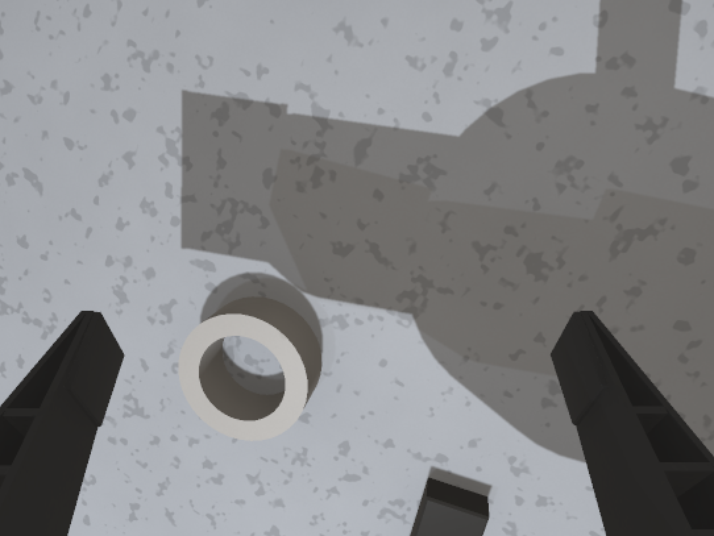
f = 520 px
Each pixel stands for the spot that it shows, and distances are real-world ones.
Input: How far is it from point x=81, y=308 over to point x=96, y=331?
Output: roughly 11.1 centimetres
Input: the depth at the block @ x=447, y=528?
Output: roughly 18.8 centimetres
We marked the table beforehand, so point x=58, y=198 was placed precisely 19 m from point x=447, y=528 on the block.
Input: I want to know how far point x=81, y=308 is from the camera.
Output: roughly 20.9 centimetres
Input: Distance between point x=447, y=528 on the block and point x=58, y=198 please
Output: About 19 centimetres, going by the photo. Is 19 m a typo?
